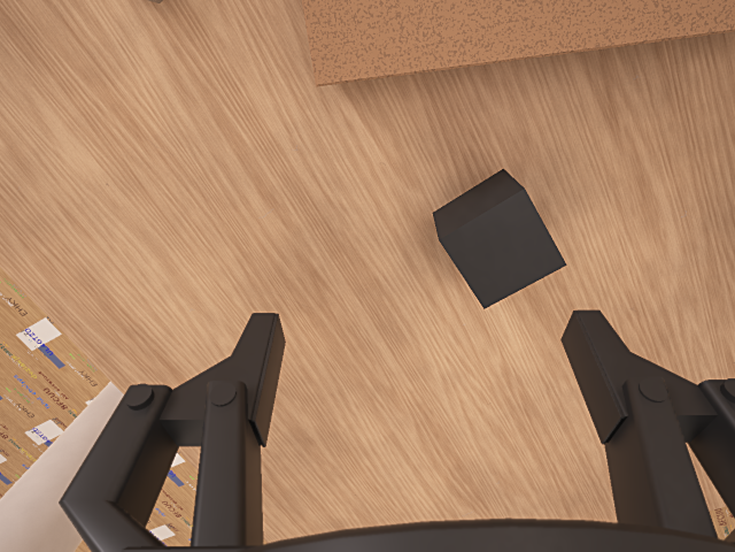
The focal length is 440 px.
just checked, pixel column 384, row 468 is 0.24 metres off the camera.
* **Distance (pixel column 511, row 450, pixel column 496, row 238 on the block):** 0.136 metres.
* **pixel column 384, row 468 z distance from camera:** 0.24 metres.
